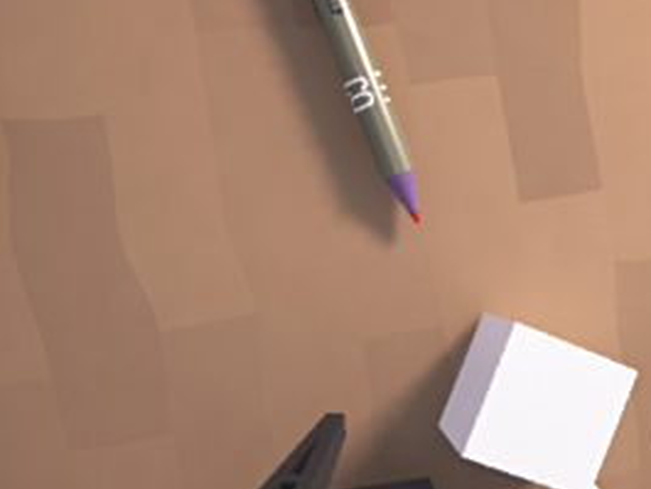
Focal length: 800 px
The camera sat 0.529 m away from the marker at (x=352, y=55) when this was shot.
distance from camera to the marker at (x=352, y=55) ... 0.529 m.
